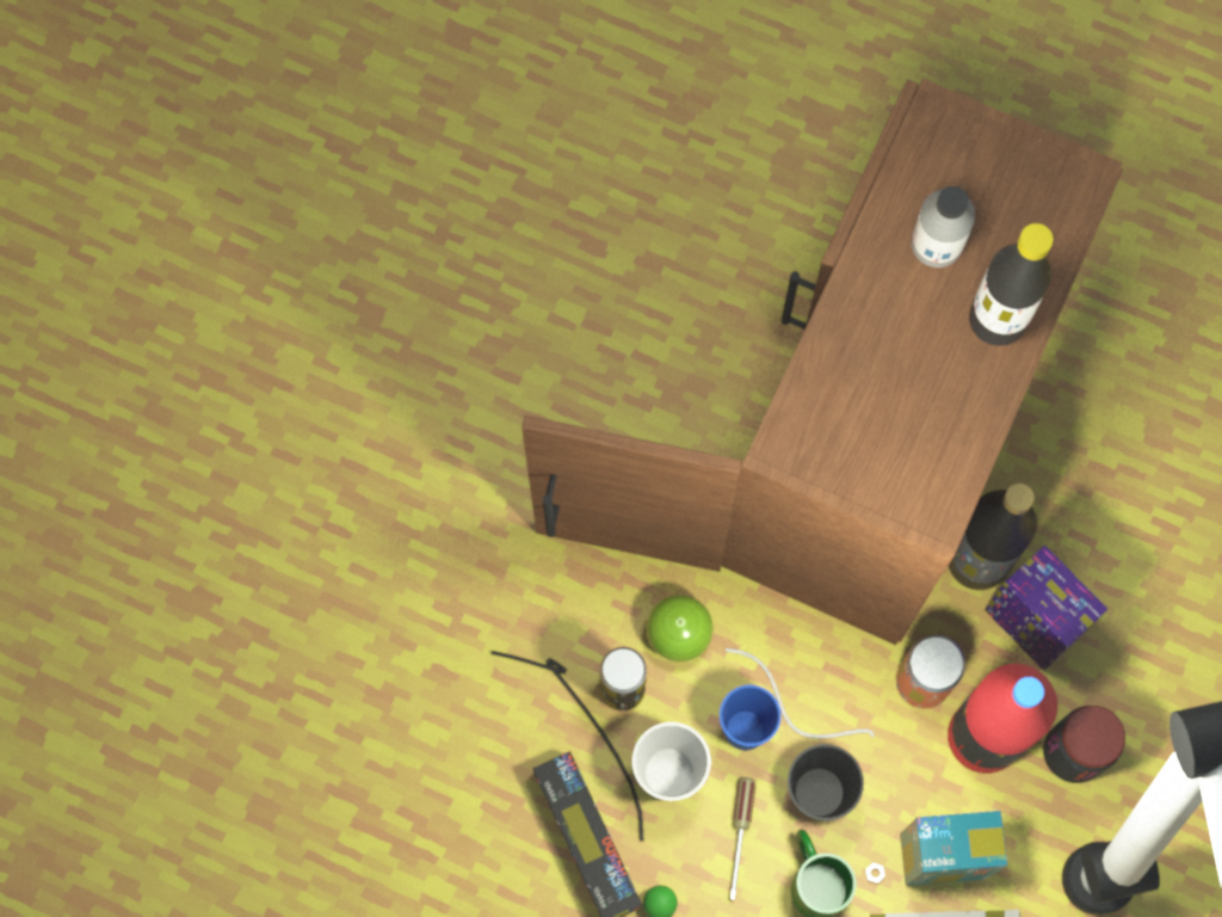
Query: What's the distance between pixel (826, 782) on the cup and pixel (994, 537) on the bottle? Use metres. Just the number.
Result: 0.36
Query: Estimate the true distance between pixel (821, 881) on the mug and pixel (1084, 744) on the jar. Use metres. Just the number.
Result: 0.34
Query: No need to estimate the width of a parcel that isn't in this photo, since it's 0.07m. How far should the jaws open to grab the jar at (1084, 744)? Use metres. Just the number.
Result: 0.07
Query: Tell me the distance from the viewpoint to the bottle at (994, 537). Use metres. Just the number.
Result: 2.64
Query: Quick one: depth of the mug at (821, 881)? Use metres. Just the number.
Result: 2.75
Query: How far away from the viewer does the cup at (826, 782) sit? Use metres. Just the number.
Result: 2.78
